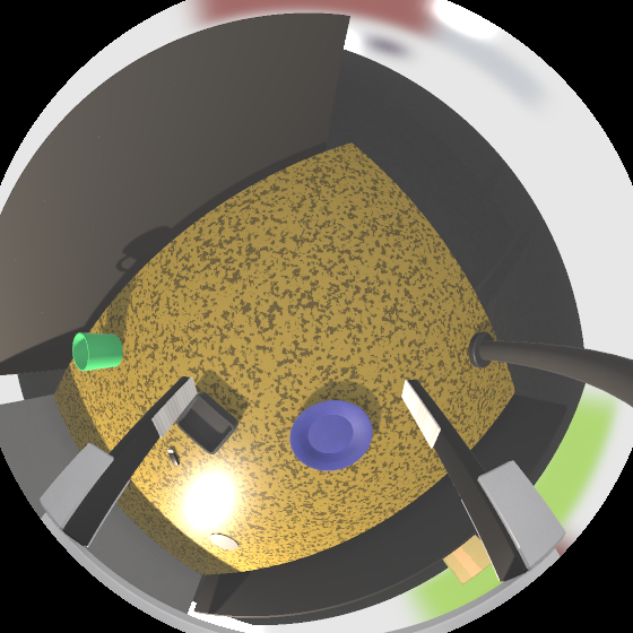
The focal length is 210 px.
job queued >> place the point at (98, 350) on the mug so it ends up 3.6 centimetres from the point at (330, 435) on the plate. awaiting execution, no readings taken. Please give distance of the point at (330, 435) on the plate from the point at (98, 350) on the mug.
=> 51.5 centimetres or so.
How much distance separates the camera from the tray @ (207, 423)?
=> The camera is 35.5 centimetres from the tray @ (207, 423).
